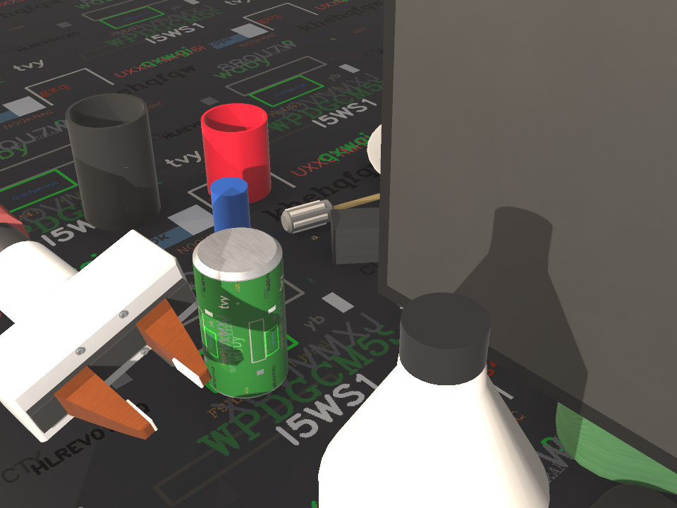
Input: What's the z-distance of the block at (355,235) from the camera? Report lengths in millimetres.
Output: 849 mm
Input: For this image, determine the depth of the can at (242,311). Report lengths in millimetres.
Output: 665 mm
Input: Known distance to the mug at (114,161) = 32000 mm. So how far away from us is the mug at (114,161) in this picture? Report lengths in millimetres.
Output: Roughly 871 mm. The 32000 mm figure must have the wrong number or unit.
